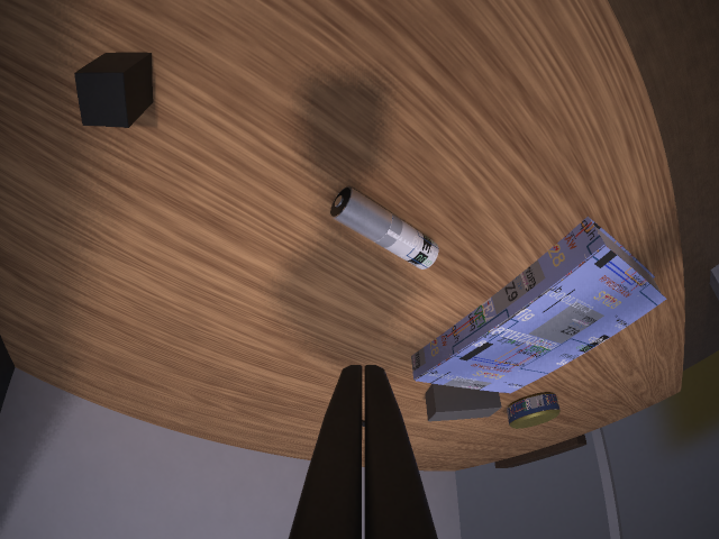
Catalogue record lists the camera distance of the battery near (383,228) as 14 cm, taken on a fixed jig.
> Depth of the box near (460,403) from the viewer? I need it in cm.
29.3
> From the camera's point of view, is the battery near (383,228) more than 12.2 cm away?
Yes
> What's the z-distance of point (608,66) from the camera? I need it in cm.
9.3
